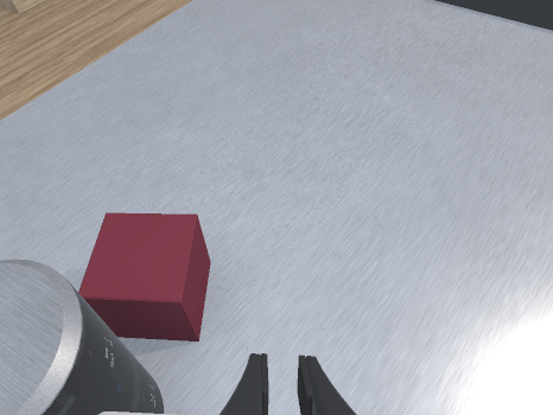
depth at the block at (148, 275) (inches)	8.3
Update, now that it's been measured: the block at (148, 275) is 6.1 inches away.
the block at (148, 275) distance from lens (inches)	6.1
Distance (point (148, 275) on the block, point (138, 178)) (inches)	4
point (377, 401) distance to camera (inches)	6.5
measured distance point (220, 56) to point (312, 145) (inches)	4.6
